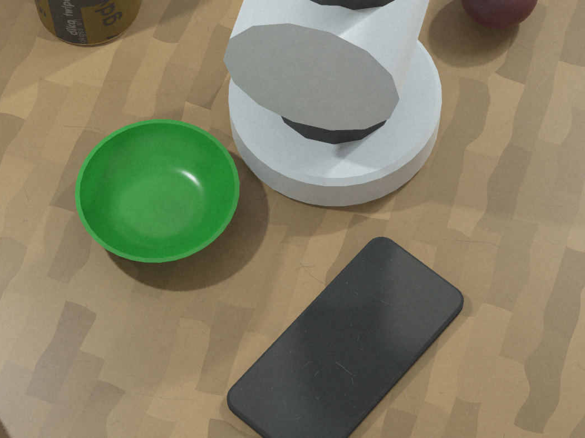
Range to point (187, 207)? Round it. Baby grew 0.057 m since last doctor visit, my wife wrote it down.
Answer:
1.09 m
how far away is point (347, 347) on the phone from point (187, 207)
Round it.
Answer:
0.15 m
